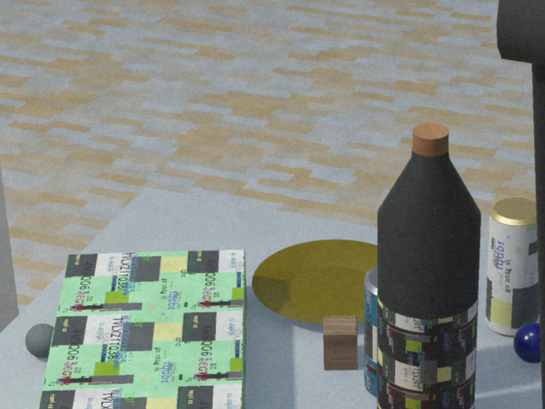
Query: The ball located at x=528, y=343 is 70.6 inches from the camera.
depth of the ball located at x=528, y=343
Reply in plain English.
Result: You said it's 70.6 inches.
